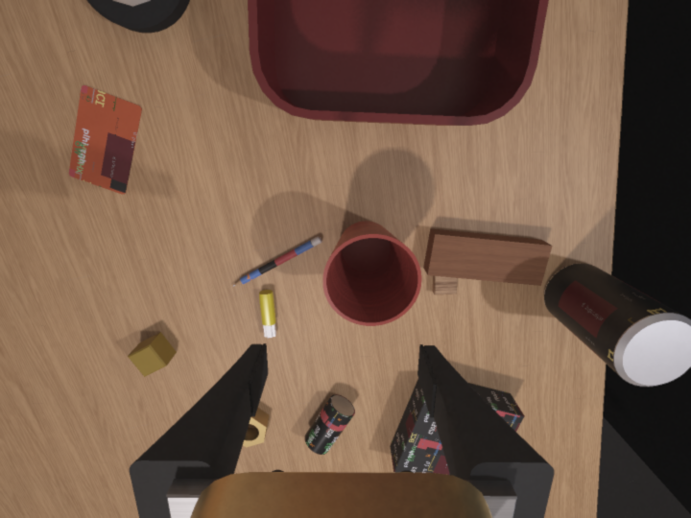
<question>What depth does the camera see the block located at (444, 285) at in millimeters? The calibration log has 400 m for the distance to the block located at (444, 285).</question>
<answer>Roughly 404 mm. The 400 m figure must have the wrong number or unit.</answer>
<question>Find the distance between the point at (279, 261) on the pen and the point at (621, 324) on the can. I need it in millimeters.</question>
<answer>roughly 301 mm</answer>
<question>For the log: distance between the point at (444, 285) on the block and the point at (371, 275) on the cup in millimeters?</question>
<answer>It's about 77 mm.</answer>
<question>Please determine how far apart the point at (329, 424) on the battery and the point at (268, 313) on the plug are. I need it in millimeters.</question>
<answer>Just about 143 mm.</answer>
